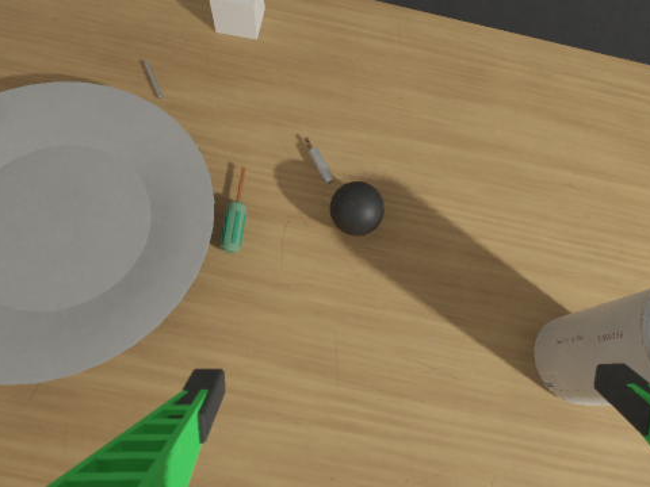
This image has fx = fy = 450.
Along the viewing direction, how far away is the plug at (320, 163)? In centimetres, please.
37.4 centimeters from the camera.
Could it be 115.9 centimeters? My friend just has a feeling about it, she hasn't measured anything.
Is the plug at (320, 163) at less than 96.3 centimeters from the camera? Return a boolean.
True
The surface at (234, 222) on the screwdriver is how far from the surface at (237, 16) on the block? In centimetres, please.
Roughly 19.5 centimeters.
